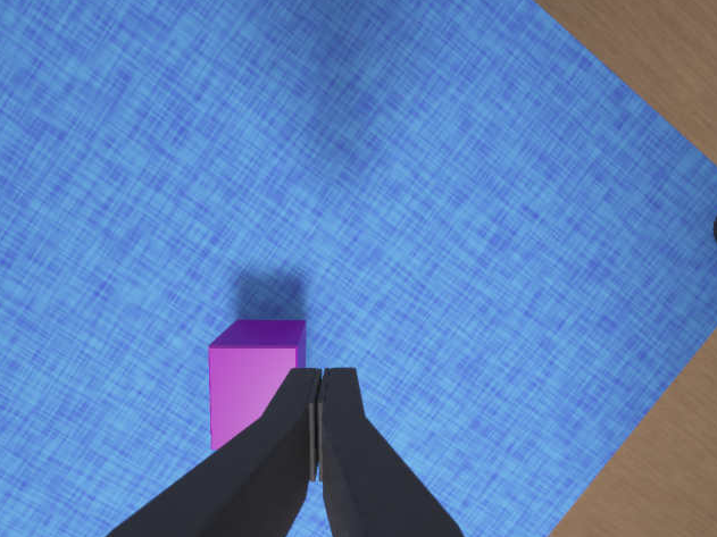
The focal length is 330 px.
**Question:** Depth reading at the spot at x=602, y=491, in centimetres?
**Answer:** 128.4 centimeters

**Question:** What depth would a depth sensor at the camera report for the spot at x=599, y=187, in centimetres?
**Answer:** 24 centimeters

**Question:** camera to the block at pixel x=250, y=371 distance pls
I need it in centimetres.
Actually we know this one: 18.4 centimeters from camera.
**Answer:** 18.4 centimeters

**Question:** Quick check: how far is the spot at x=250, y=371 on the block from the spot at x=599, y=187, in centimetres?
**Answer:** 26.5 centimeters

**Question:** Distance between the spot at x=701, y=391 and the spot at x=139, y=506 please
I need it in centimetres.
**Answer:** 179.2 centimeters

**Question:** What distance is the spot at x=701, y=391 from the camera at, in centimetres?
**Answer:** 125.7 centimeters

